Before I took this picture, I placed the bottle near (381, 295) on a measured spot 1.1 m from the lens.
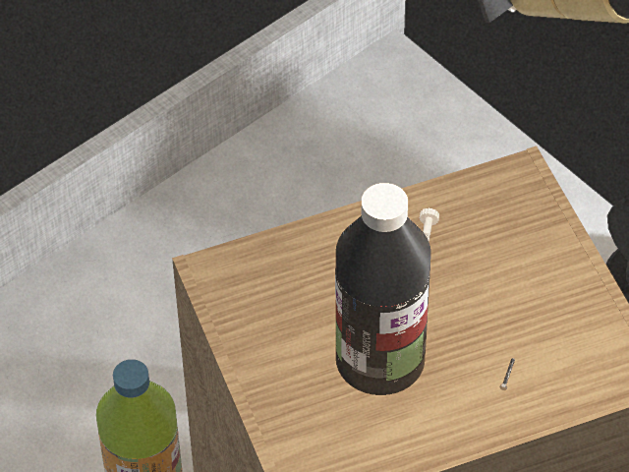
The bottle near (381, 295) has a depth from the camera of 1.1 m.
